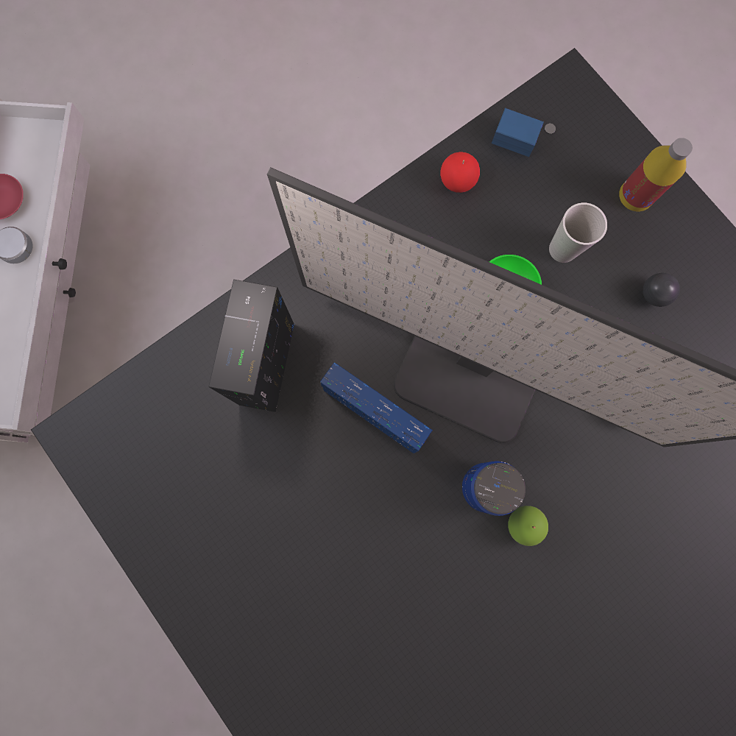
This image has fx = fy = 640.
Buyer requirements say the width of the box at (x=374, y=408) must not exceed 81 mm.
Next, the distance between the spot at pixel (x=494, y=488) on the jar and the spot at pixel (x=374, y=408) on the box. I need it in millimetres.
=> That's roughly 210 mm.
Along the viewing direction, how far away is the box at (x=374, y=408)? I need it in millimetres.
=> Estimated at 962 mm.
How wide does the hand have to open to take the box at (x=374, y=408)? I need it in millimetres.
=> Something like 43 mm.
